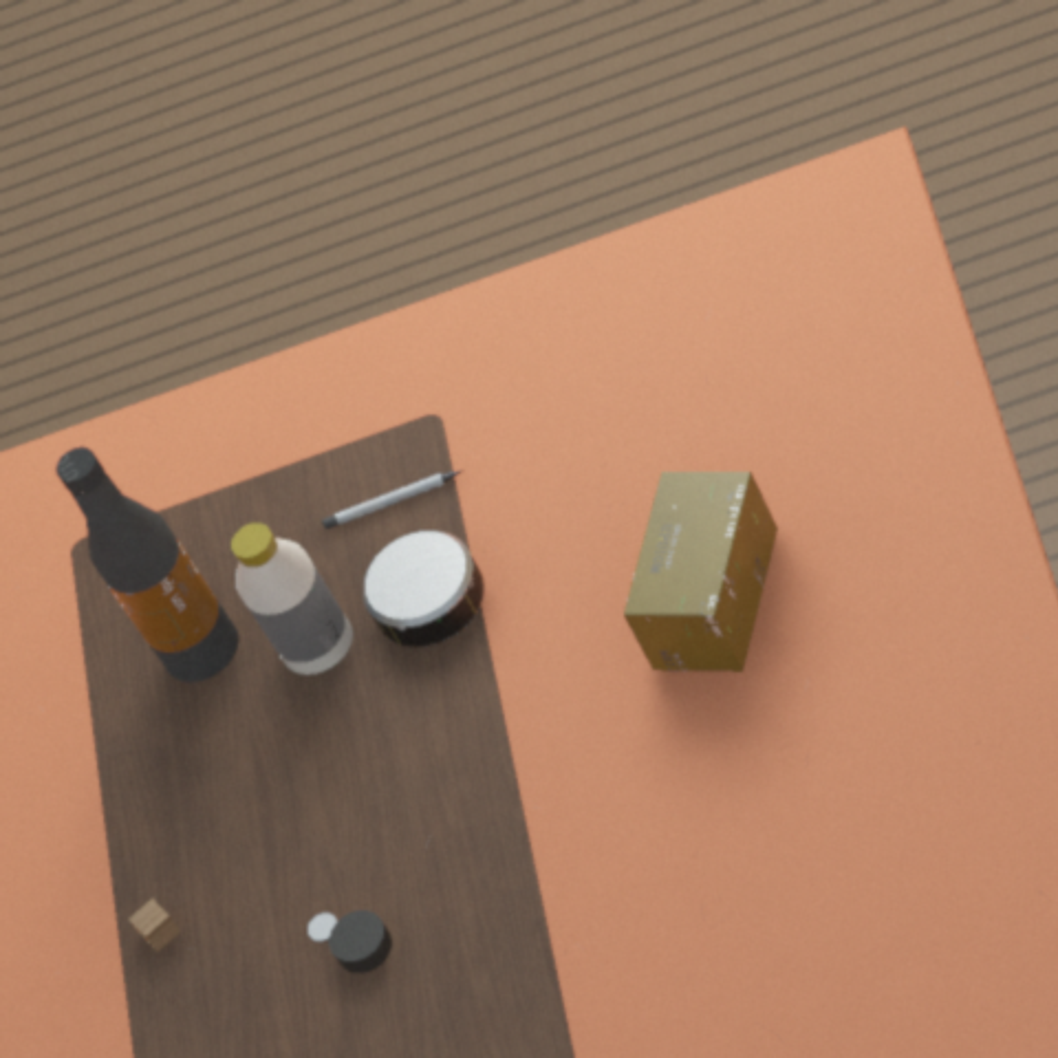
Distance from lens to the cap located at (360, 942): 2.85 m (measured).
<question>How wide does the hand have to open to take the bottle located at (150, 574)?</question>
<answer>0.06 m</answer>
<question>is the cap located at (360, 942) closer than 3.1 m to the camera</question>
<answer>yes</answer>
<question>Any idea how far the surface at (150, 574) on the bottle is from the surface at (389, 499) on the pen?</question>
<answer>0.22 m</answer>
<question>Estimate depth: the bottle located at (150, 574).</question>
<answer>2.96 m</answer>
